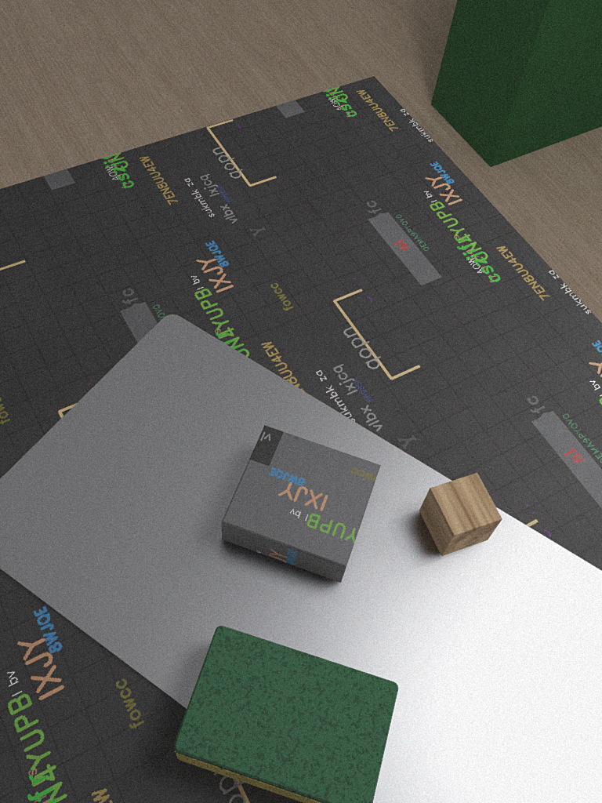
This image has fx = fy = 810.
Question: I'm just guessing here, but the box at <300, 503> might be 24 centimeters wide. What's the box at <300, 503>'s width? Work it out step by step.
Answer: Depth ≈ 49.8 cm
Opposite edges: (239, 481), (359, 523)
Apparent size = √((359 - 239)² + (523 - 481)²) = 127 px
Physical size = depth × apparent size / focal length = 49.8 × 127 / 810 = 7.8 cm
